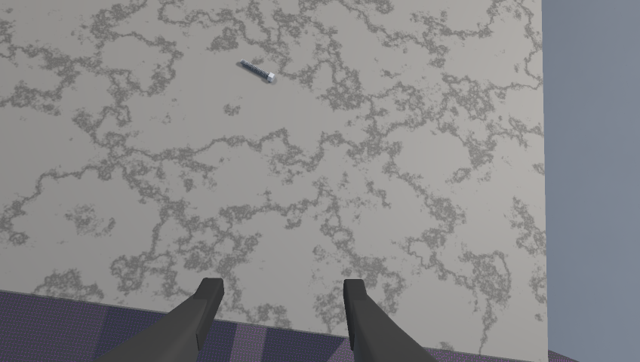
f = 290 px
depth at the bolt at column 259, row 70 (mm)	333
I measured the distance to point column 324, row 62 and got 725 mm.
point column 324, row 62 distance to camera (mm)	725
